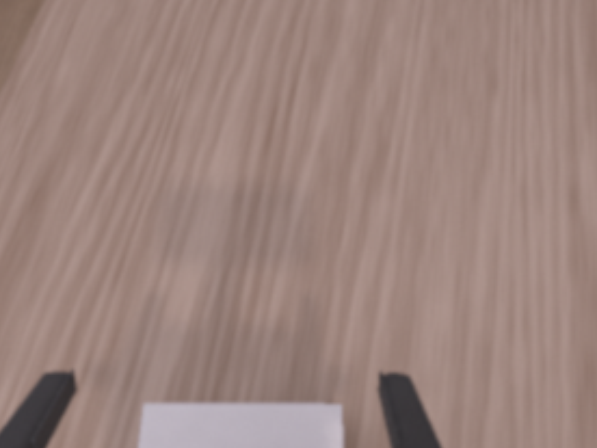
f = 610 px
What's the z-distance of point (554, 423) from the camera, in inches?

11in

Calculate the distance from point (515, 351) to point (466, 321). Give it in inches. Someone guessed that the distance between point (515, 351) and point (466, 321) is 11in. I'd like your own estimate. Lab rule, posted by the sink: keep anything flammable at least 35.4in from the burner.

1.1in

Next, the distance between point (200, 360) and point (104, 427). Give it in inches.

2.2in

